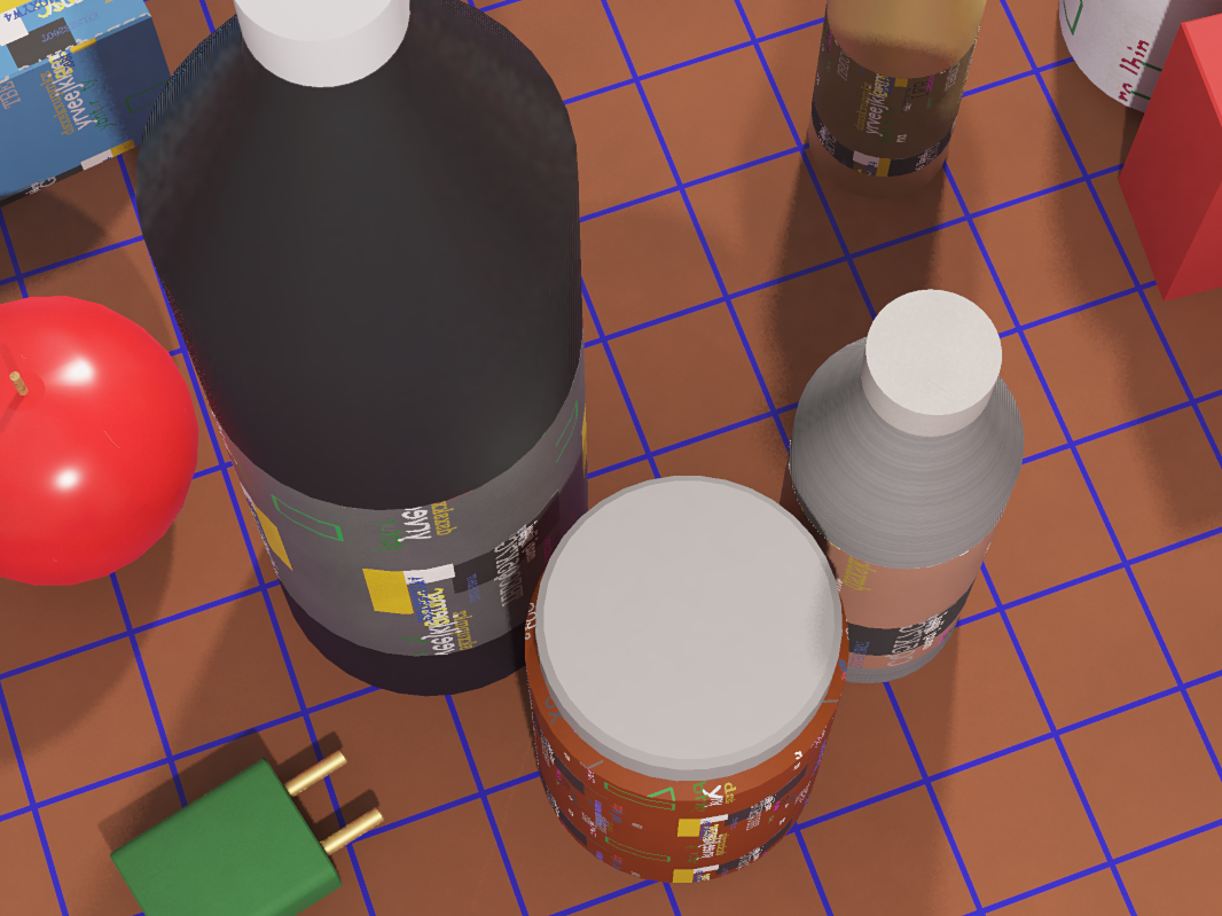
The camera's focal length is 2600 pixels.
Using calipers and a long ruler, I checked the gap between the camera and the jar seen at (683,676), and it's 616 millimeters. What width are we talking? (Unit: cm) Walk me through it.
Distance from the camera = 61.6 cm (your figure)
Edge pixels: (527, 679), (845, 679)
Size in pixels = 845 - 527 = 318 px
Physical size = distance from the camera × size in pixels / focal length = 61.6 × 318 / 2600 = 7.5 cm
